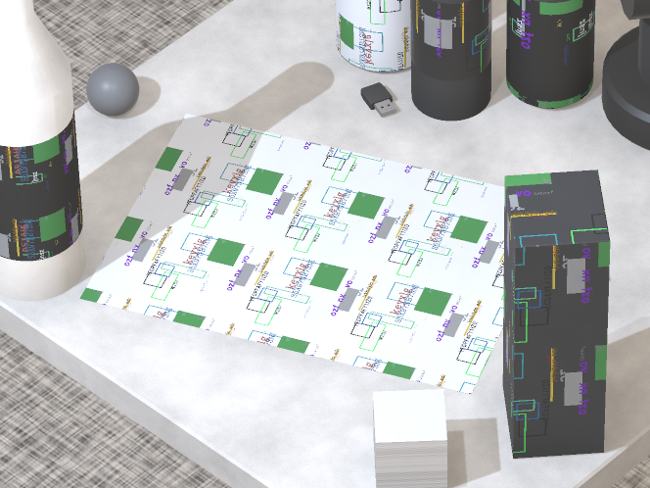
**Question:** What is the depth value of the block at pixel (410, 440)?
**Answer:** The camera is 3.14 m from the block at pixel (410, 440).

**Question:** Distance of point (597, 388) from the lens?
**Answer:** The depth is 3.15 m.

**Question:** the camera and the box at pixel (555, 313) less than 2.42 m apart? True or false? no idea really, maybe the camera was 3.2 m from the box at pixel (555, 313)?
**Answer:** False.

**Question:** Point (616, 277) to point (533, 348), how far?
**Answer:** It comes to 0.22 m.

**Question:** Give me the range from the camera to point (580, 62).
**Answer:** The depth is 3.42 m.

